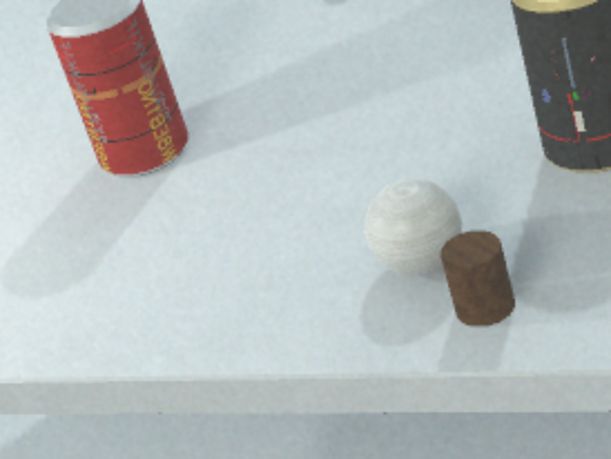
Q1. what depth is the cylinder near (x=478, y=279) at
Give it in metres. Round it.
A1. 1.02 m

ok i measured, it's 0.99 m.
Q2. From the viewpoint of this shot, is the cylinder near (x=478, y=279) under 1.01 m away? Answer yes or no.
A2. yes

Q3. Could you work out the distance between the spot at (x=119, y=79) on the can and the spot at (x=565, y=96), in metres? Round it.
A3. 0.29 m

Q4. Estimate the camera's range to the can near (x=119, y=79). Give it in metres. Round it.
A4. 1.18 m

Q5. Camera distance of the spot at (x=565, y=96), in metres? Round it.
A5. 1.07 m

